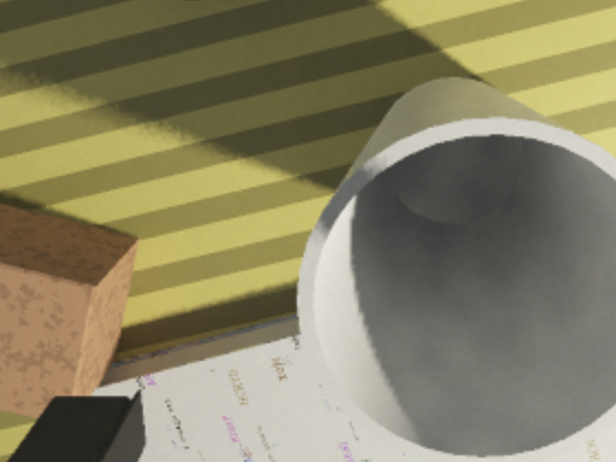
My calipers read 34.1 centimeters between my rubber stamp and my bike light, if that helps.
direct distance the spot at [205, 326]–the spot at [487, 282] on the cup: 10.7 centimeters
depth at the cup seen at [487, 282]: 21.3 centimeters
